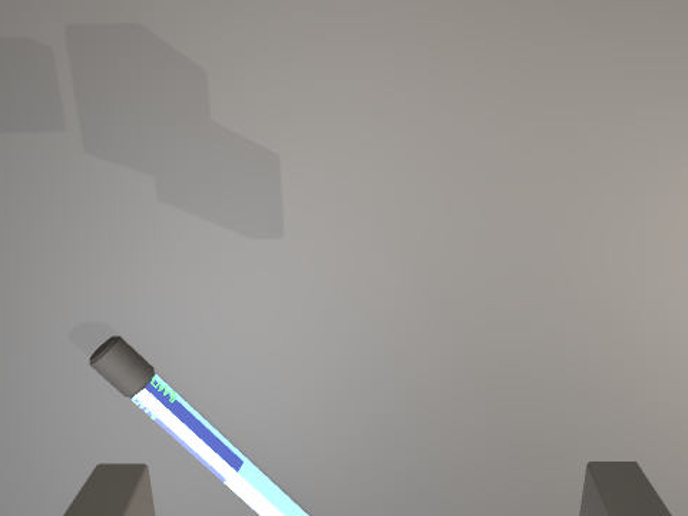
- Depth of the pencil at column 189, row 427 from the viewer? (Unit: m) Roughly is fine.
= 0.2
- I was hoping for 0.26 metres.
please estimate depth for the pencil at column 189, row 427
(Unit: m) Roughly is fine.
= 0.2
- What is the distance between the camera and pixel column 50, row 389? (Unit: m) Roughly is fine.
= 0.21
